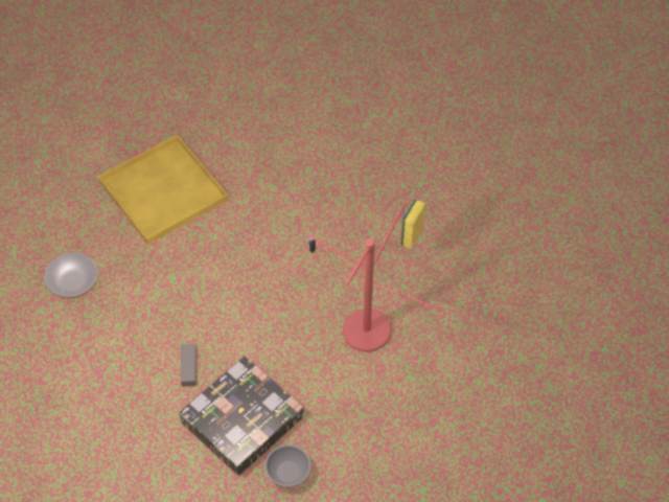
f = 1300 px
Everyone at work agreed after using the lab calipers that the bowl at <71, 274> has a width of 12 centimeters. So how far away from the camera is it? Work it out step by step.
True size = 12.0 cm (as stated)
Edge pixels: (45, 275), (96, 275)
Size in the image = 96 - 45 = 51 px
Depth = focal length * true size / size in the image = 1300 * 12.0 / 51 = 305.9 cm
